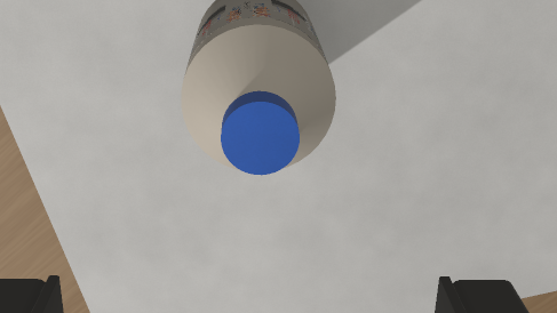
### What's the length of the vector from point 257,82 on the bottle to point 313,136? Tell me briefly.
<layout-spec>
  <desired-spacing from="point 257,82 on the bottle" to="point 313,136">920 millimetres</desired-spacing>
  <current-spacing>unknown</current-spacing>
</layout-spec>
About 41 millimetres, straight-line.

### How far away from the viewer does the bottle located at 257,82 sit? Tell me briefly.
Roughly 278 millimetres.

